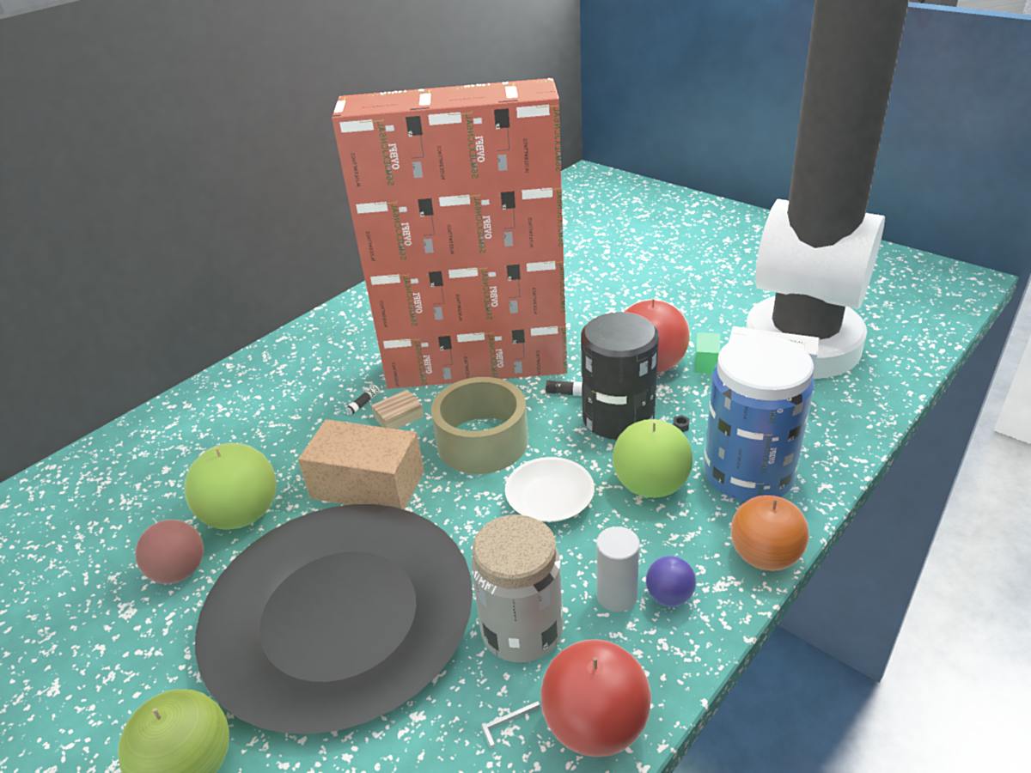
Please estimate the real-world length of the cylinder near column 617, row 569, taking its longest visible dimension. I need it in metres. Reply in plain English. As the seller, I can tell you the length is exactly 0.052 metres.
The span of the cylinder near column 617, row 569 along its longest direction is 0.052 metres.
